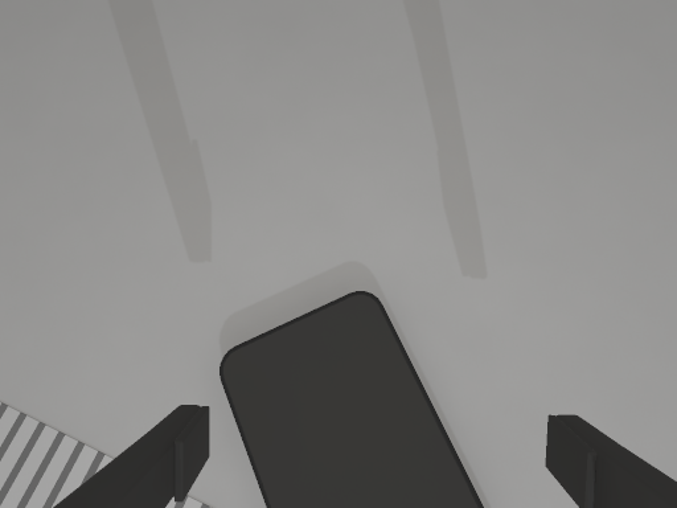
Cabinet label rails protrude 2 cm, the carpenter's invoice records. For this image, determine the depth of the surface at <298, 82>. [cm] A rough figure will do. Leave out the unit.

21

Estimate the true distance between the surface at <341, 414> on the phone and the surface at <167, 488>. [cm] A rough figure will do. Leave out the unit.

7

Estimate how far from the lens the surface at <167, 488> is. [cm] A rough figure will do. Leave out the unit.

10

